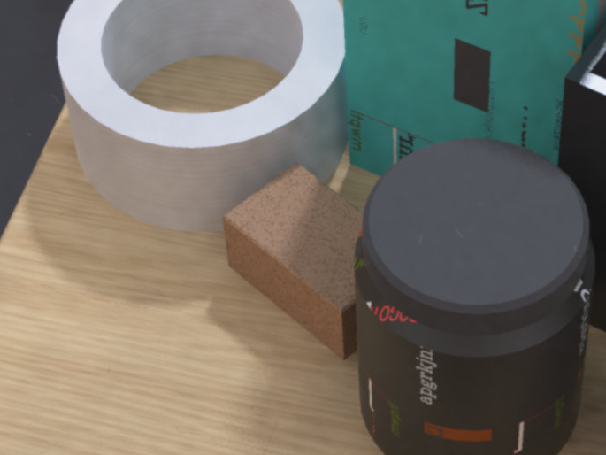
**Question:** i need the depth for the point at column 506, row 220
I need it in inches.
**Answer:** about 24.5 inches

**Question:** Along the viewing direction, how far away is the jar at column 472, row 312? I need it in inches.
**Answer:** about 23.7 inches

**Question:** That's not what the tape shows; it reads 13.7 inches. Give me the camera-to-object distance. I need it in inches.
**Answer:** 13.7 inches

